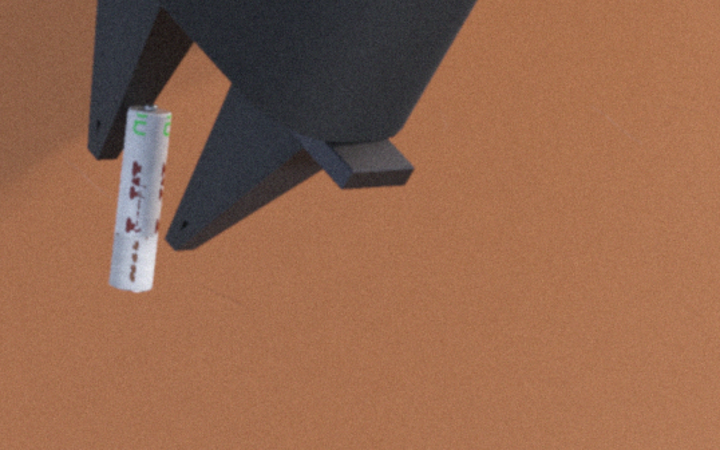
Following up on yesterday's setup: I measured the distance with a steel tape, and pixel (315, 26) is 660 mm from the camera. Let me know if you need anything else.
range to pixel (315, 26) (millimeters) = 660
